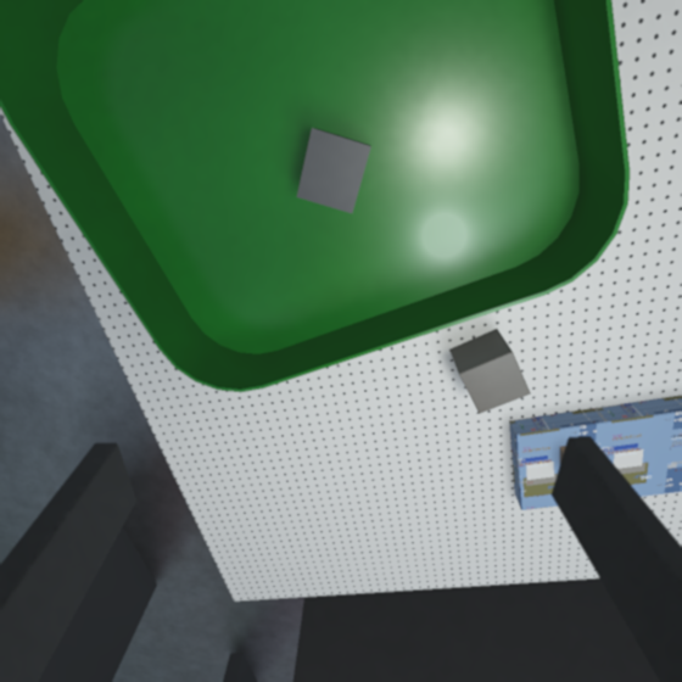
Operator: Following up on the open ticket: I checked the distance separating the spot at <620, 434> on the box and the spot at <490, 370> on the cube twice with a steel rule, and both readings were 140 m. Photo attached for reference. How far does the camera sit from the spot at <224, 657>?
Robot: 2013 millimetres.
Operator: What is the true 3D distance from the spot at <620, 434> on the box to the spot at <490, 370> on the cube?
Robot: About 144 millimetres, going by the photo. Is 140 m a typo?
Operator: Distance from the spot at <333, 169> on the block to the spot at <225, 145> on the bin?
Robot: 86 millimetres.
